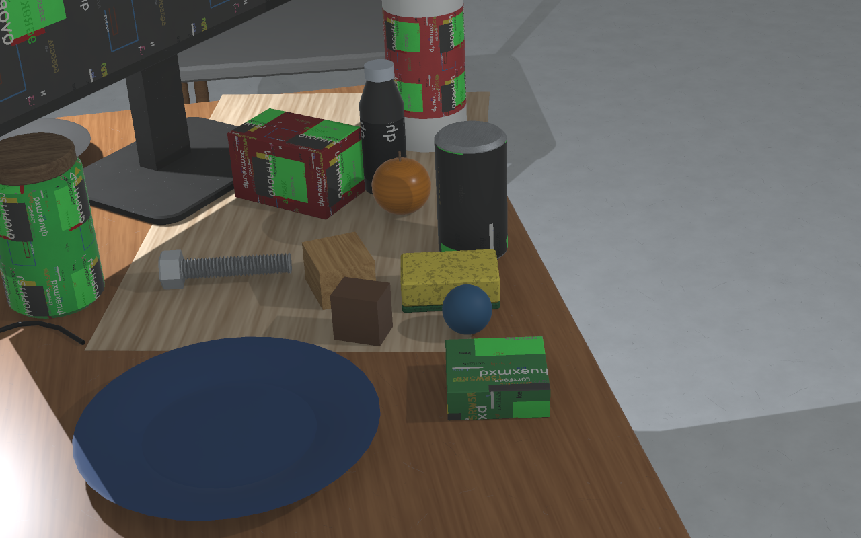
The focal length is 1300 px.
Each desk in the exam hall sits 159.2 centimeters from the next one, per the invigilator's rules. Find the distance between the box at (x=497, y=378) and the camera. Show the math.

Actual span ≈ 7.8 cm
Opposite edges: (446, 380), (547, 376)
Apparent span = √((547 - 446)² + (380 - 376)²) = 101 px
Distance from the camera = focal length × actual span / apparent span = 1300 × 7.8 / 101 = 100.4 cm
